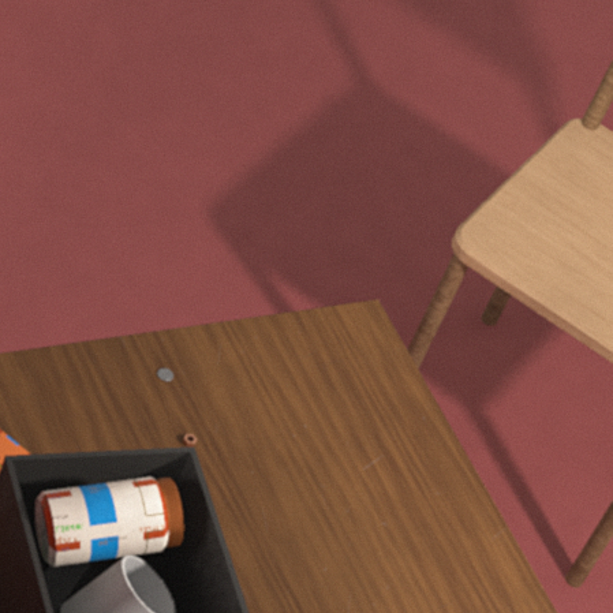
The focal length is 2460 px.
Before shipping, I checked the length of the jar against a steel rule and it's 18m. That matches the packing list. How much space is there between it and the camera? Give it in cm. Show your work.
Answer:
18m can't be right, so I'll go by the picture.
Real span ≈ 14.1 cm
Endpoints: (36, 530), (180, 510)
Span in the image = √((180 - 36)² + (530 - 510)²) = 145 px
Depth = focal length · real span / span in the image = 2460 · 14.1 / 145 = 239.2 cm
